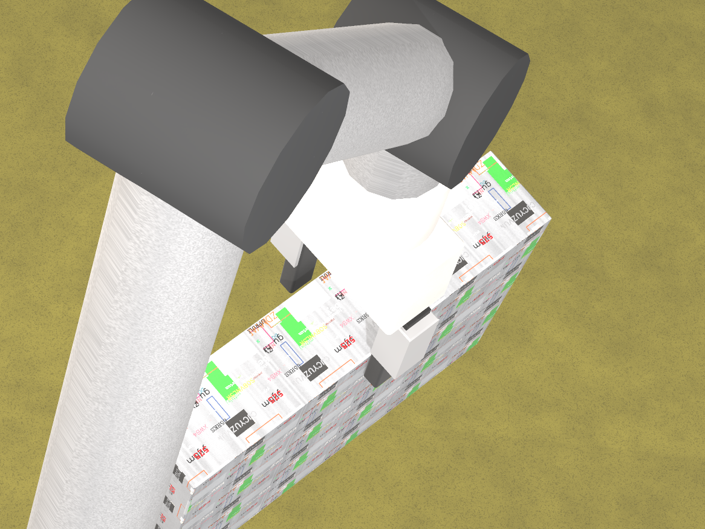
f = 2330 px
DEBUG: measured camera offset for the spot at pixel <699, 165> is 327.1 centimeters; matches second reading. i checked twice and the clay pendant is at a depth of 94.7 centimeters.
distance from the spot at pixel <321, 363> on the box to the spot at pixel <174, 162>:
48.2 centimeters.
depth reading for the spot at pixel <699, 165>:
327.1 centimeters.
